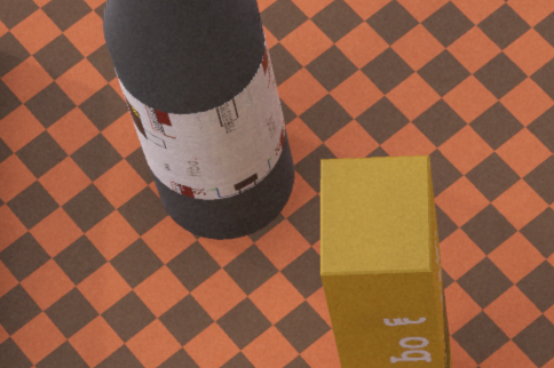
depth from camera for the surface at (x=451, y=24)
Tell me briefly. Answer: The distance between the lens and the surface at (x=451, y=24) is 103.6 cm.
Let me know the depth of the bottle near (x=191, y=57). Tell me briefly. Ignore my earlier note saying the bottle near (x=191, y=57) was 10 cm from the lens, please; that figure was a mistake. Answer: The depth of the bottle near (x=191, y=57) is 86.9 cm.
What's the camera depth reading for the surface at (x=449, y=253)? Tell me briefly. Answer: Along the camera's viewing axis, the surface at (x=449, y=253) is 98.7 cm out.
